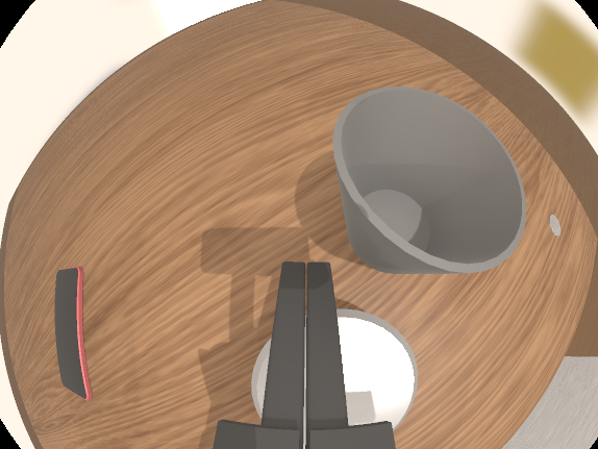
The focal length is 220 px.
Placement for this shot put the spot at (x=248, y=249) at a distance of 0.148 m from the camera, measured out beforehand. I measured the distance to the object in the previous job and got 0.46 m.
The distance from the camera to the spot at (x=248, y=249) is 0.148 m.
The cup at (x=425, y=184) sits 0.131 m from the camera.
